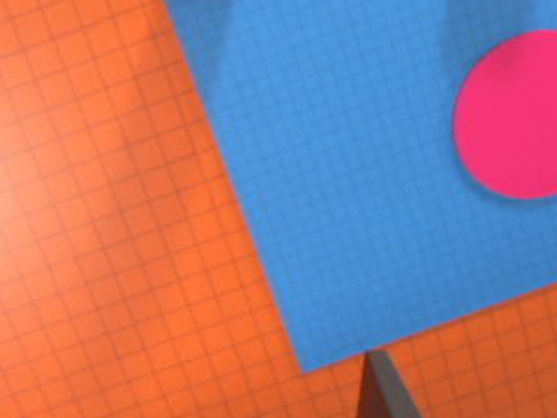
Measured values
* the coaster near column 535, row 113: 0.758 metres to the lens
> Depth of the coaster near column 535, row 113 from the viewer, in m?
Based on your figure, 0.758 metres.
